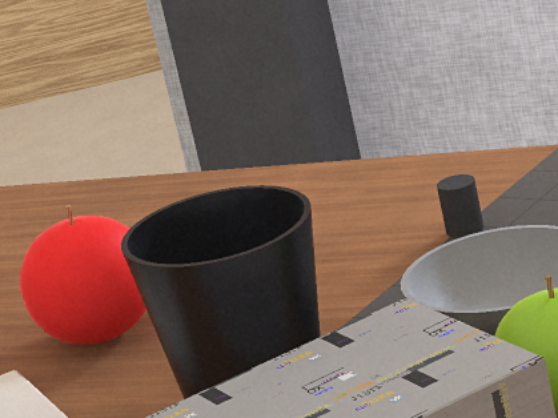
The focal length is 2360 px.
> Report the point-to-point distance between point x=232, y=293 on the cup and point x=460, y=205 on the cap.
23.6 centimetres
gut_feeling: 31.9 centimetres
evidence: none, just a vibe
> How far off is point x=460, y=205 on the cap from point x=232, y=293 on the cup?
23.6 centimetres
